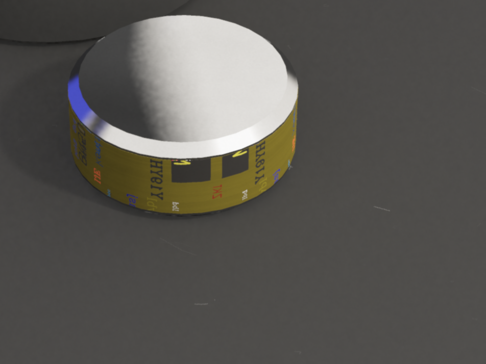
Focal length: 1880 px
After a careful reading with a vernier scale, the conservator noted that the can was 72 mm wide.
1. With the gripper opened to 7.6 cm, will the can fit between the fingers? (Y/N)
Y
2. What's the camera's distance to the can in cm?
58.6
